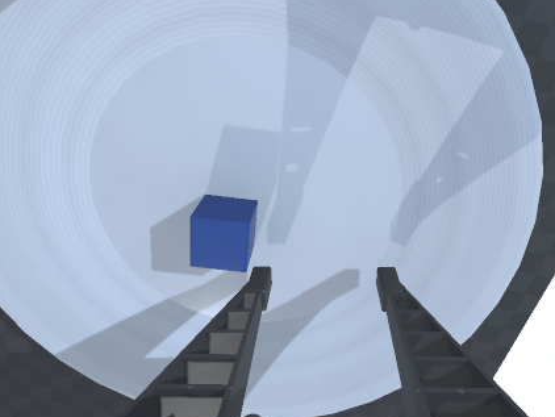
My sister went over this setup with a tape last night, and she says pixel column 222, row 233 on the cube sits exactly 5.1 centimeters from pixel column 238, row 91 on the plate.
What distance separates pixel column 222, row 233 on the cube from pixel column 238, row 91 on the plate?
5.1 centimeters.
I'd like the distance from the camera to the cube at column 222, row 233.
13.5 centimeters.
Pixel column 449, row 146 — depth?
12.8 centimeters.
